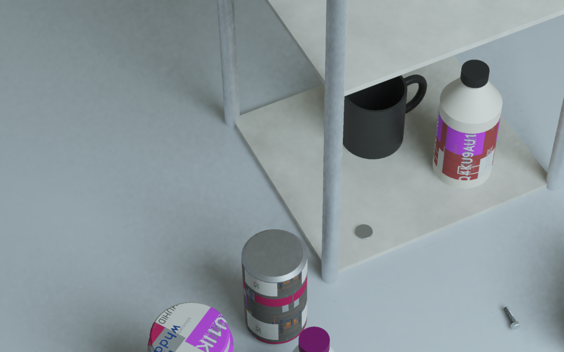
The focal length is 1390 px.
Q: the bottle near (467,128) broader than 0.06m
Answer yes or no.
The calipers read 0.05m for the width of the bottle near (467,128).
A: No.
